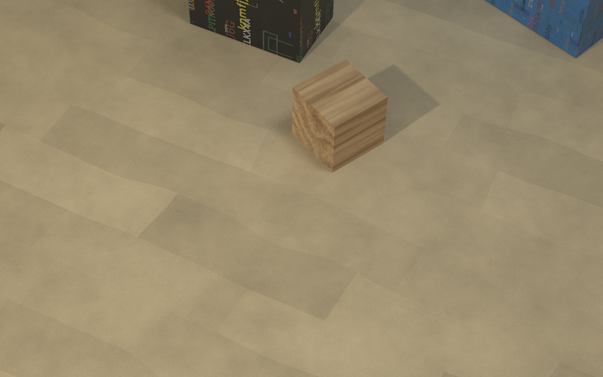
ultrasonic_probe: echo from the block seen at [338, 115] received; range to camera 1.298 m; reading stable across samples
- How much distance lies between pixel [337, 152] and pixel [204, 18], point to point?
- 0.256 m
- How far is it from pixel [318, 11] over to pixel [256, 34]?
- 0.074 m
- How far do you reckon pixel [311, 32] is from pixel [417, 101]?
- 0.142 m
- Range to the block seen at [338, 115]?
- 1.298 m
